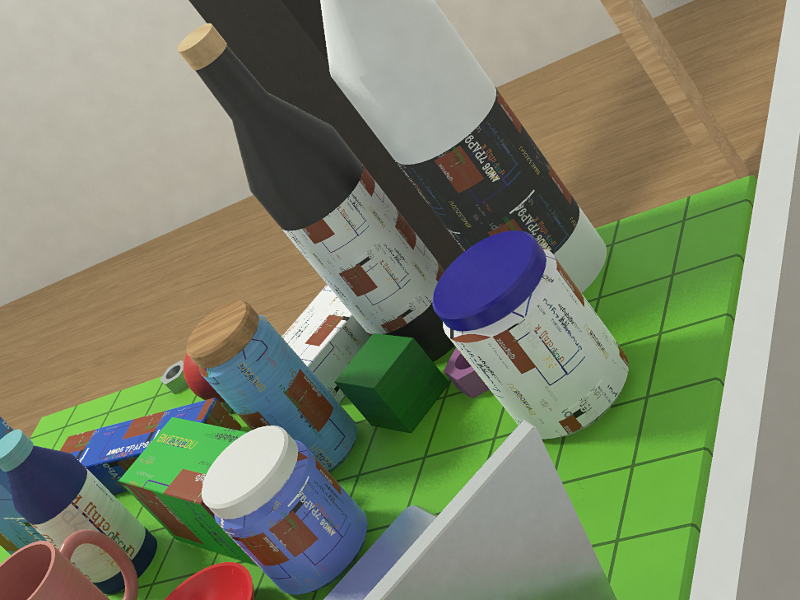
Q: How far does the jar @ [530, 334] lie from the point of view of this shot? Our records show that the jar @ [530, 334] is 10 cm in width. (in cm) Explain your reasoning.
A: Physical size ≈ 10.0 cm (as stated)
Edges: (480, 376), (582, 295)
Size in the image = √((582 − 480)² + (376 − 295)²) = 130 px
Focal length ≈ 1630 px
Depth = focal length × physical size / size in the image = 1630 × 10.0 / 130 = 125.4 cm
